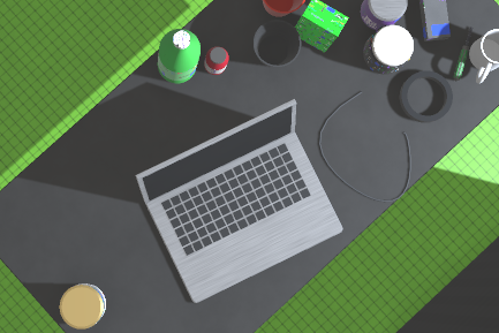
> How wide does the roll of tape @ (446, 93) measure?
That'd be about 0.1m.
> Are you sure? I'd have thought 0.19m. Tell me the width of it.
The roll of tape @ (446, 93): about 0.1m.
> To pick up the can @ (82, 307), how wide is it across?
Approximately 0.07m.
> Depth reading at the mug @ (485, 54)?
That's 3m.
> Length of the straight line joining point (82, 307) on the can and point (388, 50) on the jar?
I'd say 0.77m.
